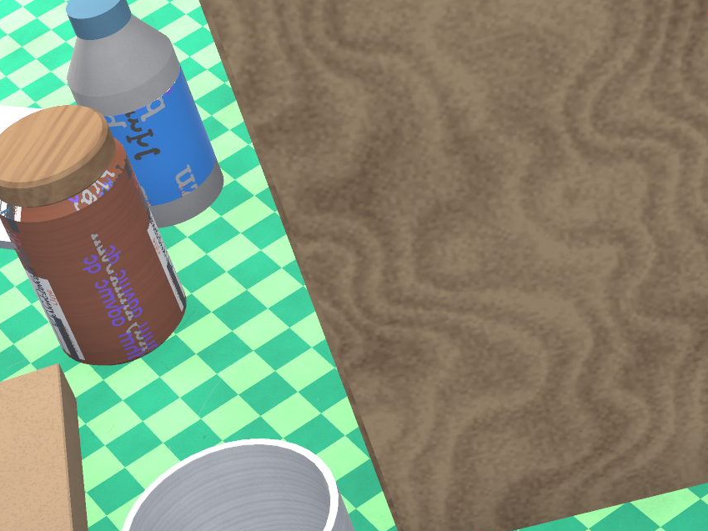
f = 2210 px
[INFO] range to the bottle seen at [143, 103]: 110.2 centimeters
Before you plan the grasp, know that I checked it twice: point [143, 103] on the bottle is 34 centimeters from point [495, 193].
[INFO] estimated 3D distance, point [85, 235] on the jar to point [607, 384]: 27.7 centimeters
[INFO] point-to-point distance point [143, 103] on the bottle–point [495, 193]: 34 centimeters
